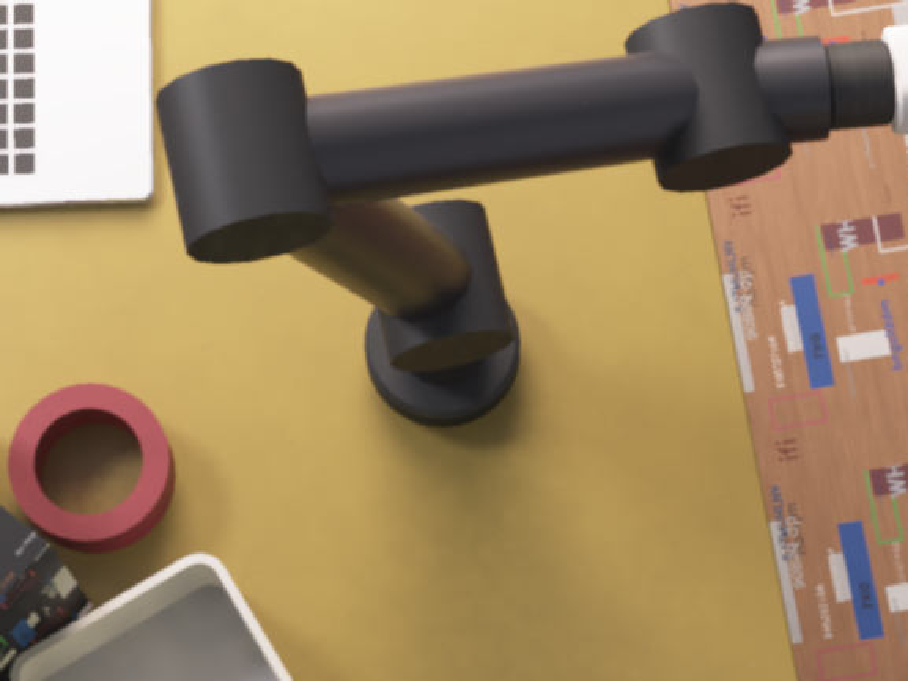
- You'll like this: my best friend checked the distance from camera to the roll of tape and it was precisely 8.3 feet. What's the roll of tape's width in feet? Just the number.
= 0.4
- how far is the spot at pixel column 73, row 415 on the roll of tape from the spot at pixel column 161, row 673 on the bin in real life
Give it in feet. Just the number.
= 0.7
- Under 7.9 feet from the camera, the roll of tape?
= No
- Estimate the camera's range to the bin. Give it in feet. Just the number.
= 8.3
